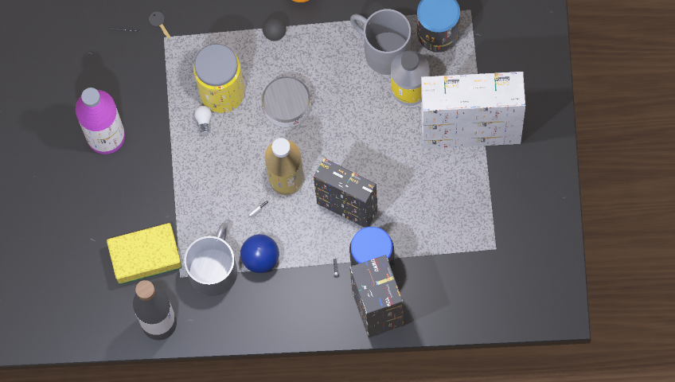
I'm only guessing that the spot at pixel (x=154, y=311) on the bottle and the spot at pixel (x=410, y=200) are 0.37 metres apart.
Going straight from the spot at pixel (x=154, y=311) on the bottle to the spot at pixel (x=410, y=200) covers 0.51 metres.
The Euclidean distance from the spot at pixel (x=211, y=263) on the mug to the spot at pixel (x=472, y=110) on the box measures 0.53 metres.
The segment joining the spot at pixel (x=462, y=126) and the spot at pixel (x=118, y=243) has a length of 0.62 metres.
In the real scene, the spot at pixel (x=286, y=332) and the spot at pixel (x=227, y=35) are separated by 0.55 metres, point to point.
